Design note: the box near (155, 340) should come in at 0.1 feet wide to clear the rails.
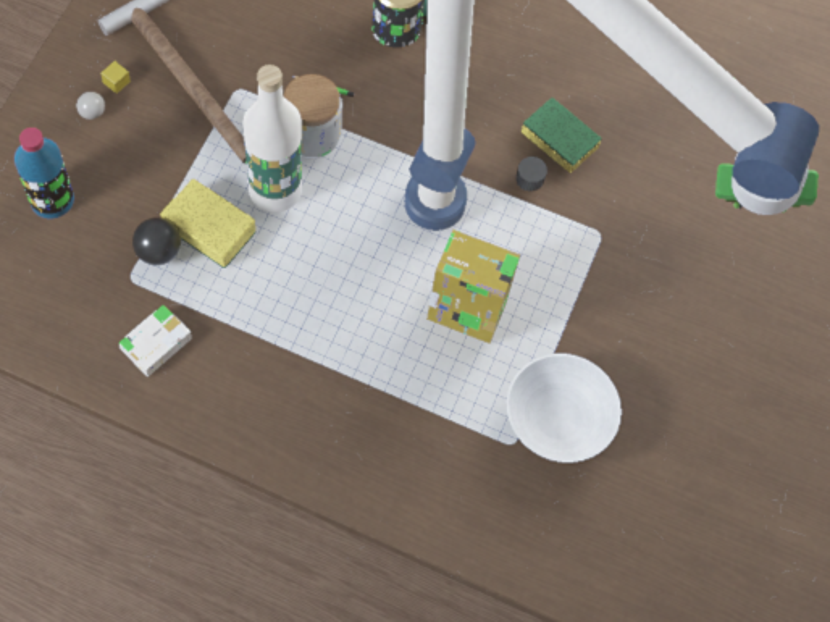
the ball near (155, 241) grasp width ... 0.2 feet.
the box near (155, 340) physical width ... 0.3 feet.
